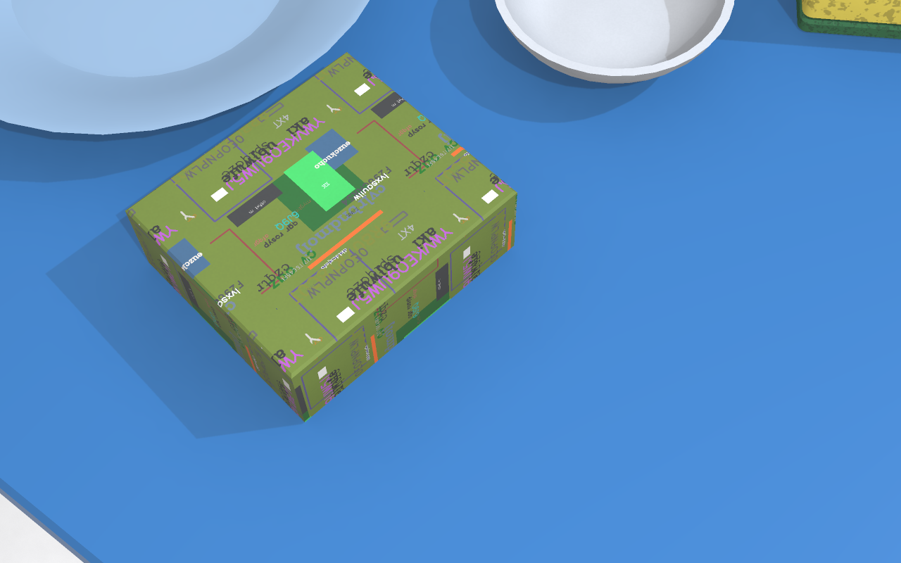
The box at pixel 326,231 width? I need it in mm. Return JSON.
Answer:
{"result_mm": 89}
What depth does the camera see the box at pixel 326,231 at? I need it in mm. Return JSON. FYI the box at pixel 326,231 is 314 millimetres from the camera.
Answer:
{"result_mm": 314}
